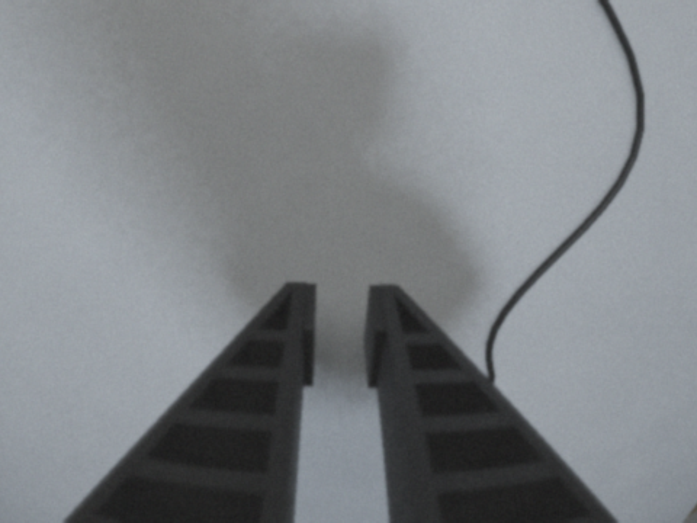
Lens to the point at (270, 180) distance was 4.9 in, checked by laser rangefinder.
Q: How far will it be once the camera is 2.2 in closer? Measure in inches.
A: 2.7 in
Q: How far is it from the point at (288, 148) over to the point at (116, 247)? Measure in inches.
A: 3 in
